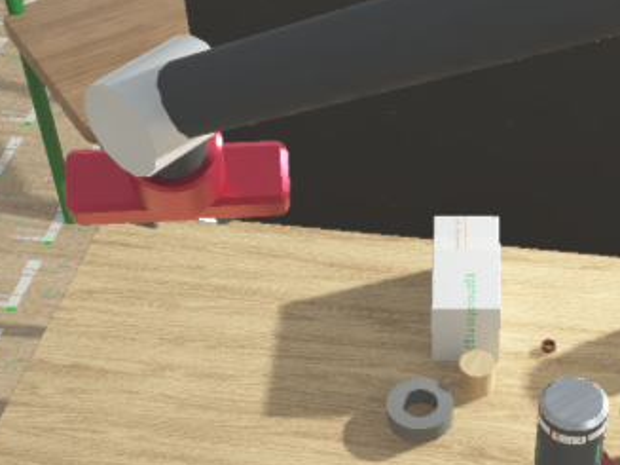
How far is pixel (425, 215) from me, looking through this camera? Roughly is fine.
Around 1.69 m.
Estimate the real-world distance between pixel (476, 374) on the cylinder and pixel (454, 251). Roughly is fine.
Around 0.13 m.
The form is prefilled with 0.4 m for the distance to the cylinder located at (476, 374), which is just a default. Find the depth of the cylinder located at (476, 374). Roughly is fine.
Around 1.08 m.
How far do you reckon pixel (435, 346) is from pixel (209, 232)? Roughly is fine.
Around 0.29 m.
